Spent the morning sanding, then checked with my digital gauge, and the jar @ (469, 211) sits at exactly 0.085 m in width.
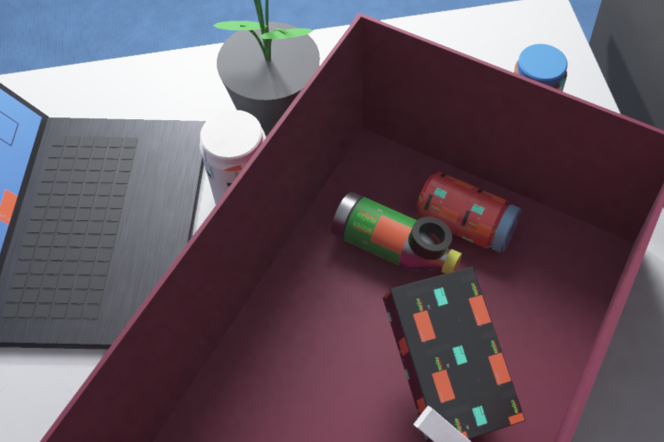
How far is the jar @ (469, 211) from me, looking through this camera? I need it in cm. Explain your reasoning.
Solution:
Actual size ~ 8.5 cm, as given
Edge pixels: (457, 235), (477, 188)
Apparent size = sqrt((477 - 457)**2 + (235 - 188)**2) = 51 px
Focal length ~ 880 px
Distance from the camera = focal length * actual size / apparent size = 880 * 8.5 / 51 = 146.7 cm
